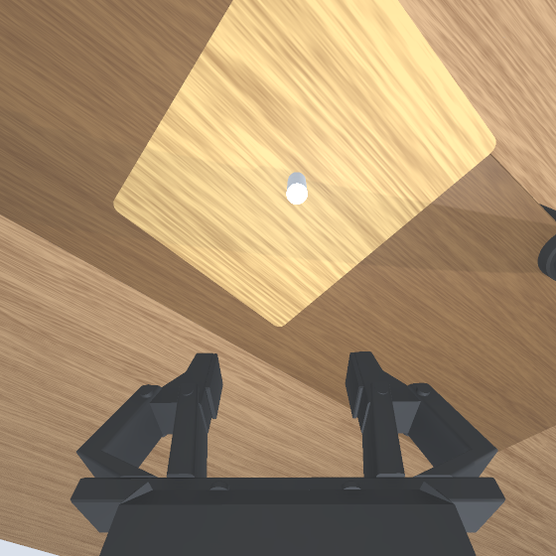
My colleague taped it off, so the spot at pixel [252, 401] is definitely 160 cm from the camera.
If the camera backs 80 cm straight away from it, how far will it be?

240 cm.

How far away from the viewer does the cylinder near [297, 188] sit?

About 35.5 cm.

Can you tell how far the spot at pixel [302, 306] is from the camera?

About 52.8 cm.

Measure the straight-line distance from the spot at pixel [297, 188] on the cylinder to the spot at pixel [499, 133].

About 91.1 cm.

